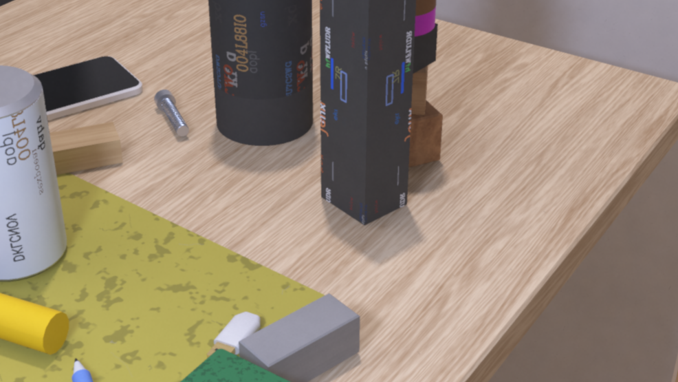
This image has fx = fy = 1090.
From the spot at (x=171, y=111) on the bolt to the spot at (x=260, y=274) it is 8.2 in.
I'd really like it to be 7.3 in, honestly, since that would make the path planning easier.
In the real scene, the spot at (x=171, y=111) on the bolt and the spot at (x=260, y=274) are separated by 8.2 in, point to point.
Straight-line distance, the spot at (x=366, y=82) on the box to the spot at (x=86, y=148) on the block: 9 in.
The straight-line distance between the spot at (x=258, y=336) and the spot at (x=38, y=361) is 5.2 in.
